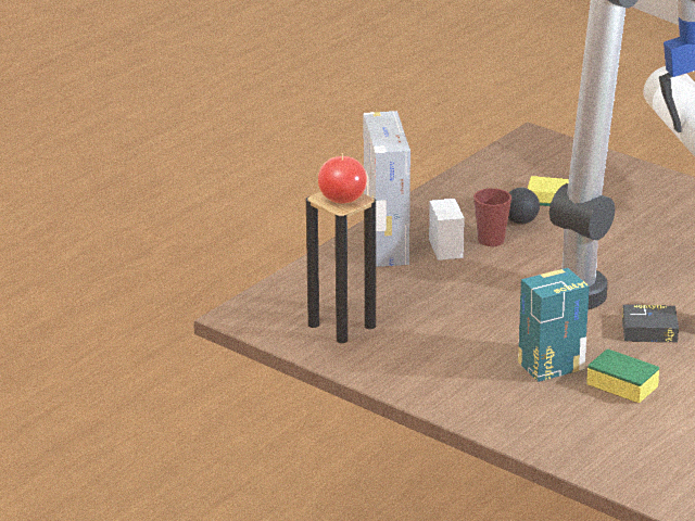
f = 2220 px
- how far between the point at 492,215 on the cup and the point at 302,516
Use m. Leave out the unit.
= 1
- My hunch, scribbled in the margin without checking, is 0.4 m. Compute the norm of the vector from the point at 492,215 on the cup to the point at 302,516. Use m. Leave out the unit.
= 1
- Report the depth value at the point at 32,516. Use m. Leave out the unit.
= 4.7
